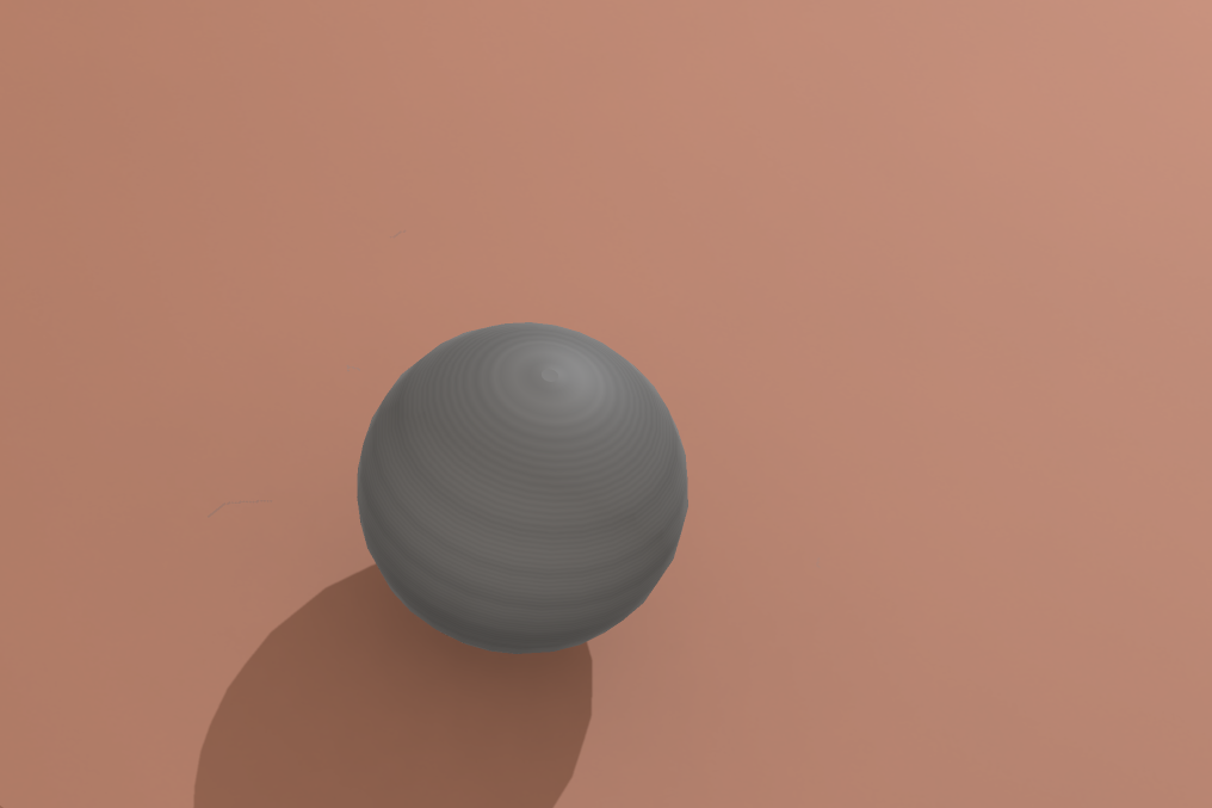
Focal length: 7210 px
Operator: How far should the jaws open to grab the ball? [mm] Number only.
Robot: 42
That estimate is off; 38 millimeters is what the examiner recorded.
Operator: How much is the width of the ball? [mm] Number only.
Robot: 38
